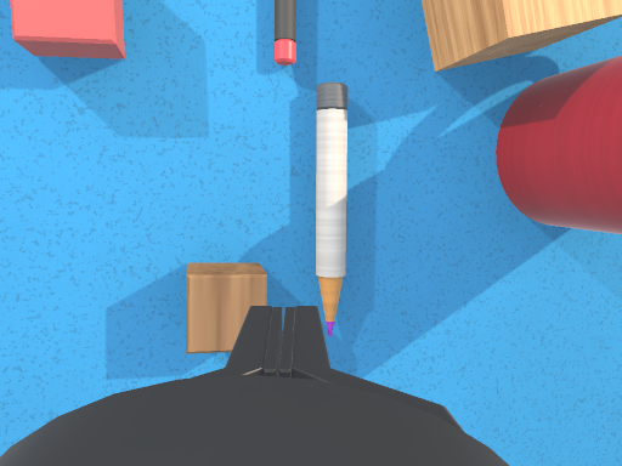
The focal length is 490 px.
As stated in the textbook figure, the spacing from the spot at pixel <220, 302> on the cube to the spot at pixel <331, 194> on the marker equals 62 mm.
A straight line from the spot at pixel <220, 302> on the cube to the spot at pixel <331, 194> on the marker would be 62 mm long.
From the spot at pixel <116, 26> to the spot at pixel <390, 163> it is 120 mm.
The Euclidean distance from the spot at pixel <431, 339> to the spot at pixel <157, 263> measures 129 mm.
